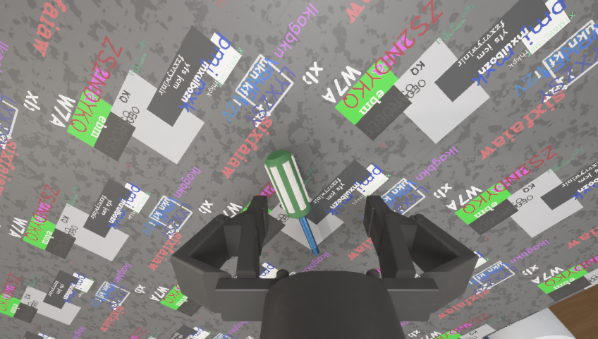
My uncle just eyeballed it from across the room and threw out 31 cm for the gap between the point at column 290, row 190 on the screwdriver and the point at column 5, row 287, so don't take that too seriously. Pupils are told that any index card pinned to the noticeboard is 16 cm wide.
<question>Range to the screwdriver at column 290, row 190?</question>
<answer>20.9 cm</answer>
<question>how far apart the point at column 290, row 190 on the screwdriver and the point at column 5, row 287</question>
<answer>39.3 cm</answer>
